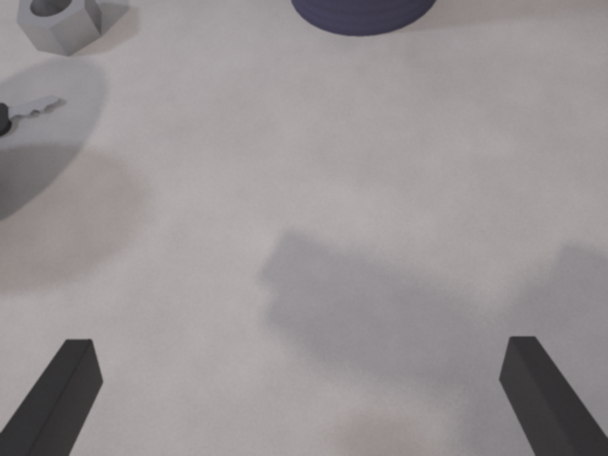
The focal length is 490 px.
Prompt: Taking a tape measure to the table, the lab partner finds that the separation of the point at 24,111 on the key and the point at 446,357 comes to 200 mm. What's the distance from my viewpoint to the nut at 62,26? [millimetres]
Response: Relative to the camera, the nut at 62,26 sits at a depth of 222 mm.

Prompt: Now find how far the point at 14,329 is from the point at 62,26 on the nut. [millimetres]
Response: The direct distance between the point at 62,26 on the nut and the point at 14,329 works out to 136 mm.

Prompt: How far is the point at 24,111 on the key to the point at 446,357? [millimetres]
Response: A straight line from the point at 24,111 on the key to the point at 446,357 would be 200 mm long.

